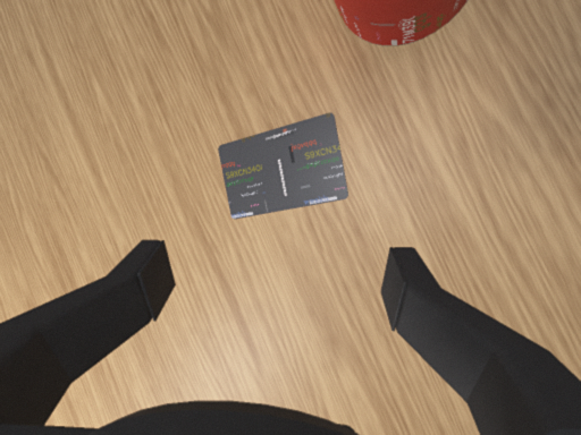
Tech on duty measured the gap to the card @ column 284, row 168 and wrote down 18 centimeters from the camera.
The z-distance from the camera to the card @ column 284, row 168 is 18 centimeters.
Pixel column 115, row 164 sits 23.1 centimeters from the camera.
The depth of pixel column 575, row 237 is 13.4 centimeters.
